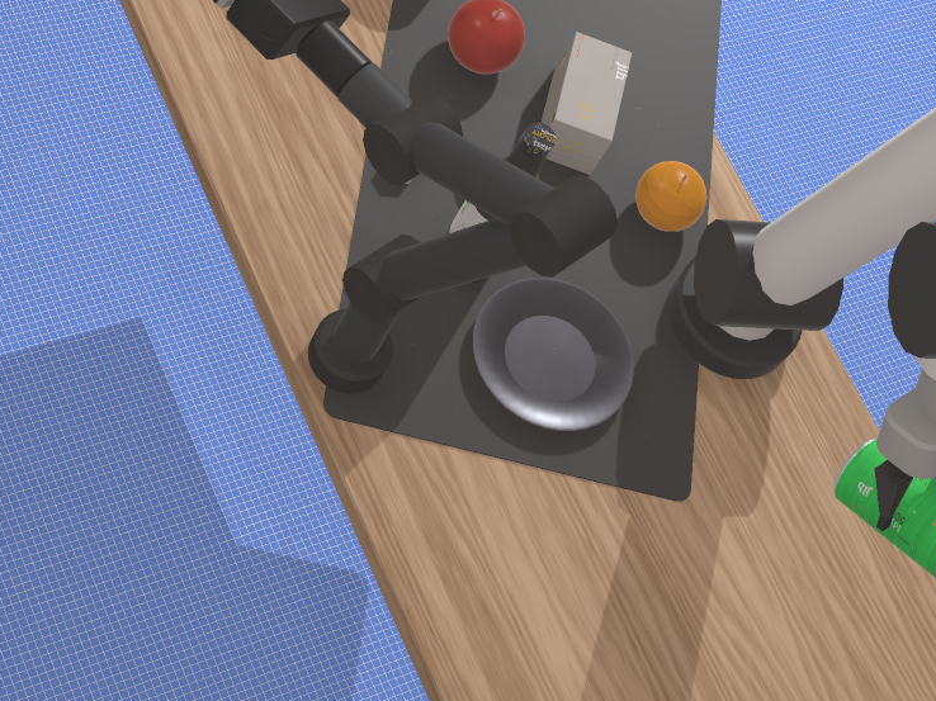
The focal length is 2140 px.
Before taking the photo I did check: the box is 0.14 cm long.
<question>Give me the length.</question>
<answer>Roughly 0.14 metres. The 0.14 cm figure must have the wrong number or unit.</answer>
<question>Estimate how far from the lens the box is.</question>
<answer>2.2 metres</answer>
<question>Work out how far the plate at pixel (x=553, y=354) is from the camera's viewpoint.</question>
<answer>2.11 metres</answer>
